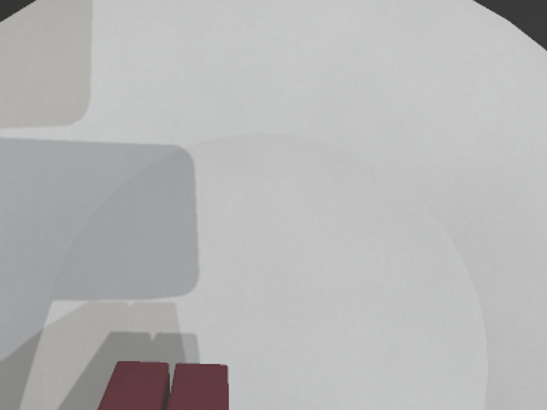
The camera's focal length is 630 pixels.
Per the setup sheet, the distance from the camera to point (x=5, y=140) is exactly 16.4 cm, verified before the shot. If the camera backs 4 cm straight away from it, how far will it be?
20.4 cm
